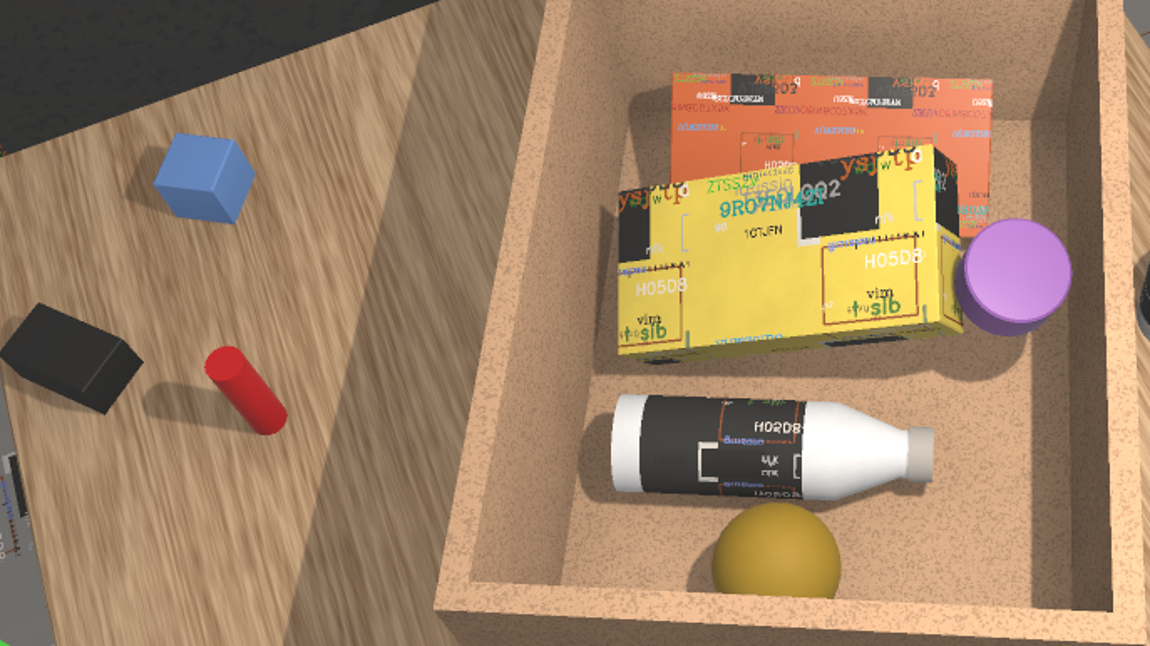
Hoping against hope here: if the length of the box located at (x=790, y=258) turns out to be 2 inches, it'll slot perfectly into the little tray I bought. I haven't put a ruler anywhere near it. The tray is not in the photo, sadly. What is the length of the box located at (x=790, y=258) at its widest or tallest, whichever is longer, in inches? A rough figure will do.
8 inches
